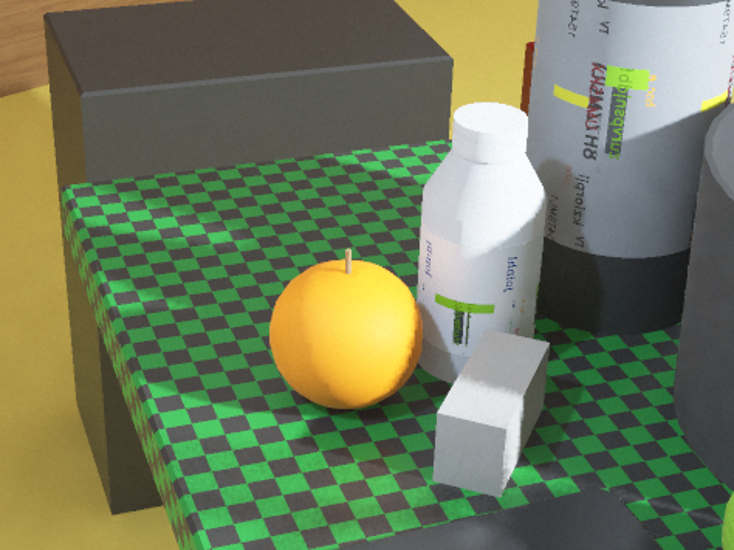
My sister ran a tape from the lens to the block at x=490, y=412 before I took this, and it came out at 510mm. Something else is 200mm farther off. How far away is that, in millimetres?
It works out to 710mm.
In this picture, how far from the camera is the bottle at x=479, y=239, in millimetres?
The depth is 543mm.
